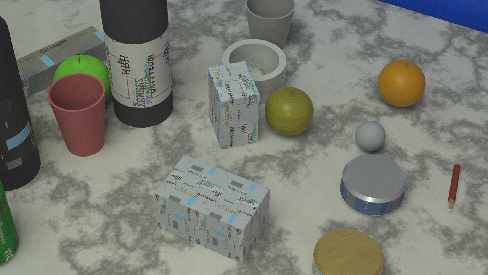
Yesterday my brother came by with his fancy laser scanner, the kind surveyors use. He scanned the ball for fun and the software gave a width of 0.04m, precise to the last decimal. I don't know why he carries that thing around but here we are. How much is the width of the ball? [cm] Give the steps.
Actual size = 4.0 cm, as given
So the width is 4.0 cm.
